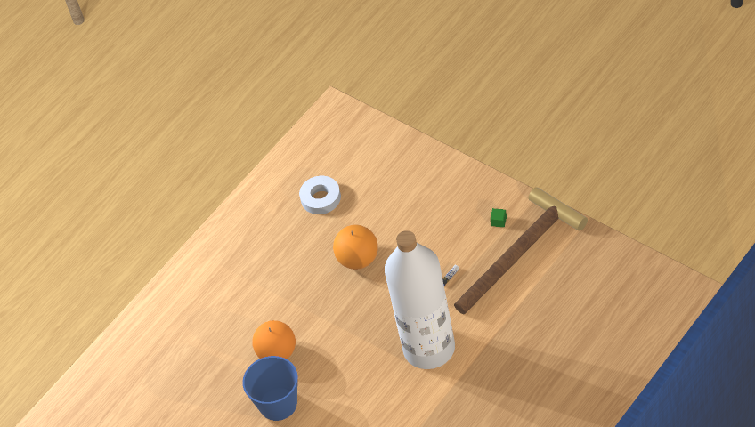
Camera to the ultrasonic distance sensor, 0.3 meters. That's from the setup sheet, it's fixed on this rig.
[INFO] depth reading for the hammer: 3.5 meters.
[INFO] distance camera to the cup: 3.4 meters.
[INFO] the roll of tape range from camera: 3.6 meters.
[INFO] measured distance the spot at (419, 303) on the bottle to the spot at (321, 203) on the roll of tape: 0.4 meters.
